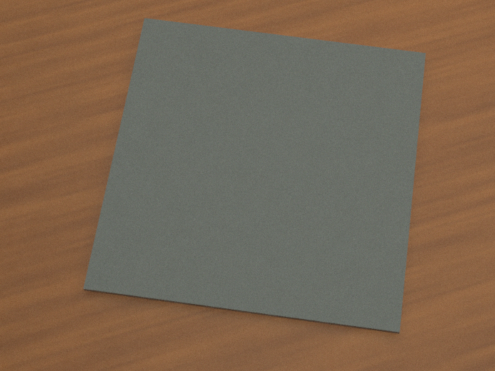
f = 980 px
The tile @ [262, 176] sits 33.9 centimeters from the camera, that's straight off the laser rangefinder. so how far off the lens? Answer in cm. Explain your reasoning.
Depth ~ 33.9 cm (as stated)
No estimate is needed, so the answer is 33.9 cm.
